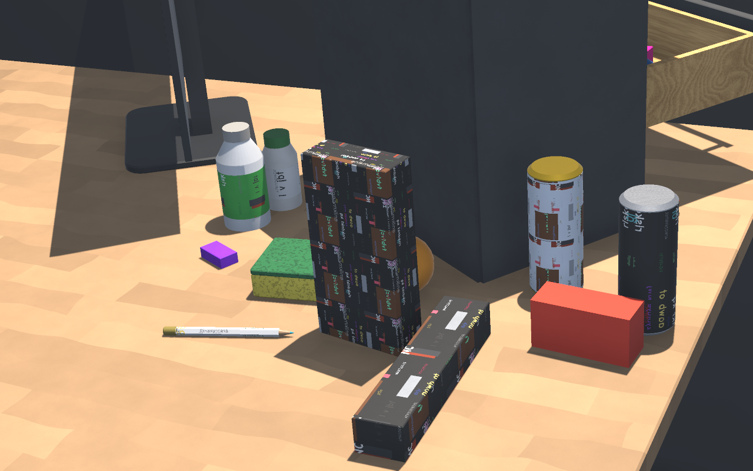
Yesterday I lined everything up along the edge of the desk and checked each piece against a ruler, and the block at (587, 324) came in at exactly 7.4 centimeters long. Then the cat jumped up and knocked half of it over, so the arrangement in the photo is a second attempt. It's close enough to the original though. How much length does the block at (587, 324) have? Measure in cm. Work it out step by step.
Real size ≈ 7.4 cm (your figure)
No estimate is needed, so the answer is 7.4 cm.
